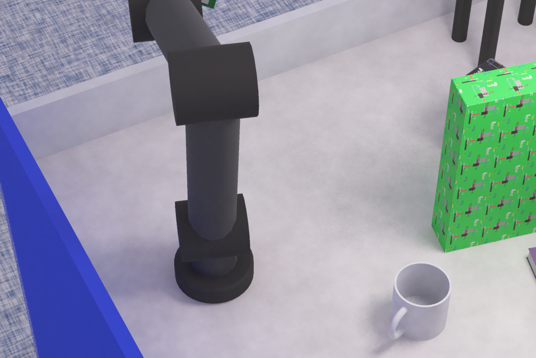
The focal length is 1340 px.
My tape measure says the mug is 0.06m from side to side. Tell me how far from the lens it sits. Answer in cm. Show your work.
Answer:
True size = 6.0 cm (your figure)
Edge pixels: (392, 298), (448, 305)
Size in the image = √((448 - 392)² + (305 - 298)²) = 56 px
Depth = focal length × true size / size in the image = 1340 × 6.0 / 56 = 143.6 cm
